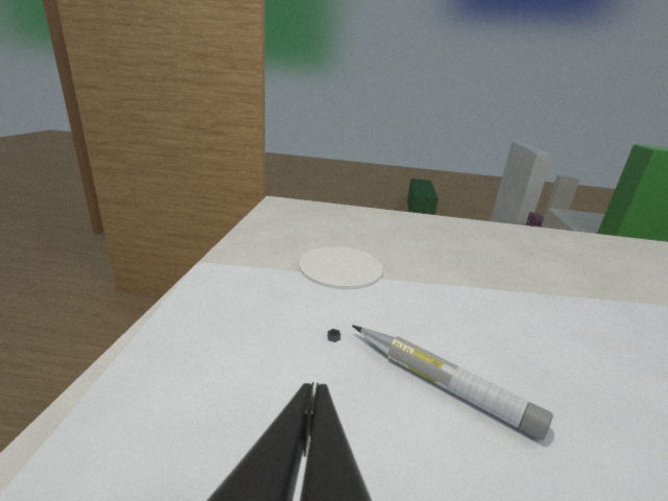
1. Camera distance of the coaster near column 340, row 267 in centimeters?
It's roughly 38.2 centimeters from the lens.
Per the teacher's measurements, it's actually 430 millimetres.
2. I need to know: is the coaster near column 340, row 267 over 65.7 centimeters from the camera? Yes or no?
No
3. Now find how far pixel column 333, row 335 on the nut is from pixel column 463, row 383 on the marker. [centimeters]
Straight line: 10.9 centimeters.
